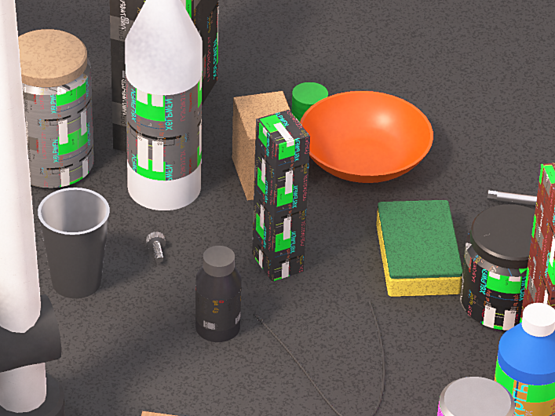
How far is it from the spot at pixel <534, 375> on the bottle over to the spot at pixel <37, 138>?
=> 59 cm
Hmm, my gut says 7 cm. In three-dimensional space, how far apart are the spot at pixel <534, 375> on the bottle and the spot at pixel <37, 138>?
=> 59 cm
